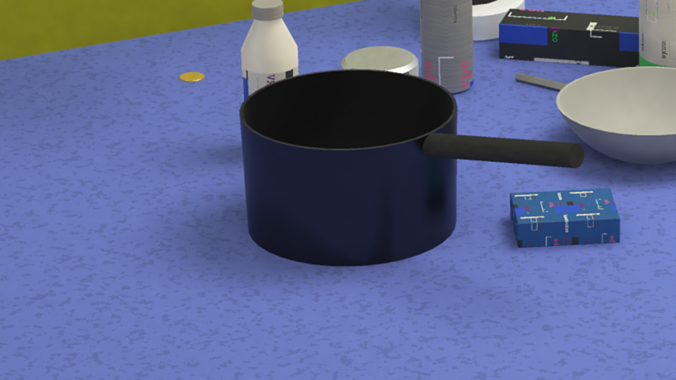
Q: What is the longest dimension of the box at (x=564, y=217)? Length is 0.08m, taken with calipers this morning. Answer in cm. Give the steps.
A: True span = 8.0 cm, as given
So the length is 8.0 cm.
